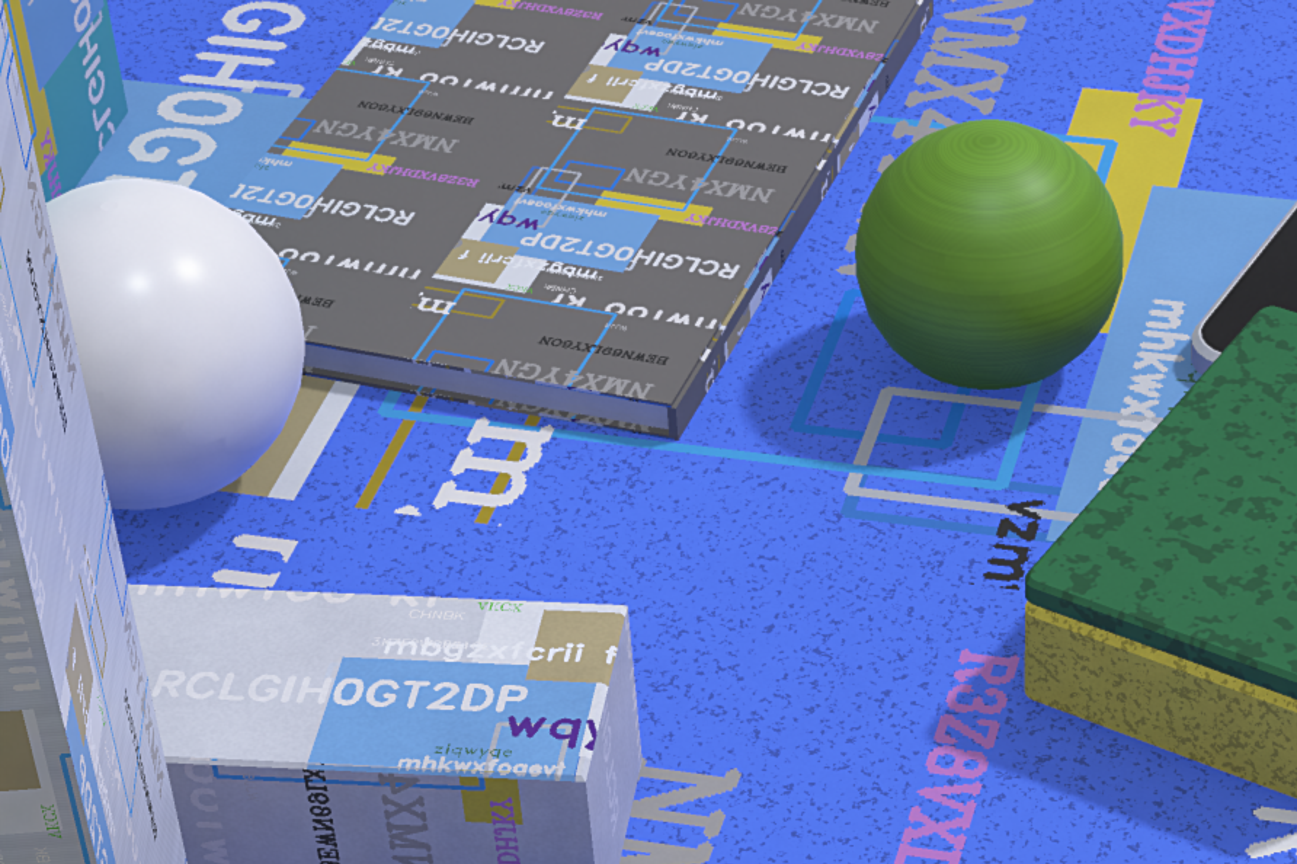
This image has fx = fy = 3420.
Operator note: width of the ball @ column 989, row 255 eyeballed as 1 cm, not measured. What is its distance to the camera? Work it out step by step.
Real size ~ 5.5 cm
Opposite edges: (855, 254), (1121, 254)
Apparent size = 1121 - 855 = 266 px
Depth = focal length * real size / apparent size = 3420 * 5.5 / 266 = 70.7 cm
